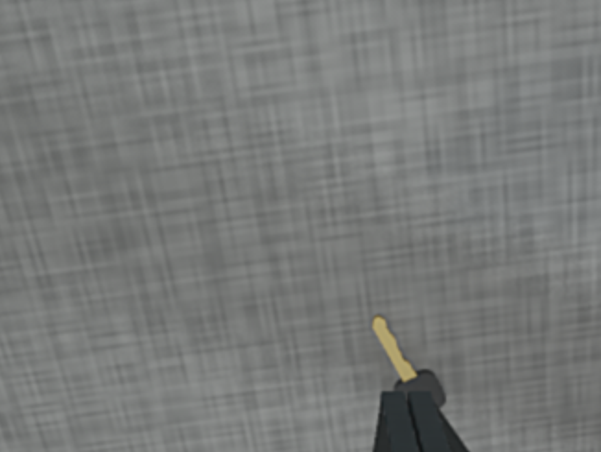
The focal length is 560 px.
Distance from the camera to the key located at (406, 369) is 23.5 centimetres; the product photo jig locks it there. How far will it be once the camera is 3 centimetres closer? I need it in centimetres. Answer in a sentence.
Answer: It works out to 20.5 centimetres.
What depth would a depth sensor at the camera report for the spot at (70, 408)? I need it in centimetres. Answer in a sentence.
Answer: The distance from the camera to the spot at (70, 408) is 24.6 centimetres.
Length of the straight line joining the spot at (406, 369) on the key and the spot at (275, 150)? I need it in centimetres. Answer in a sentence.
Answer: The direct distance between the spot at (406, 369) on the key and the spot at (275, 150) works out to 10.6 centimetres.
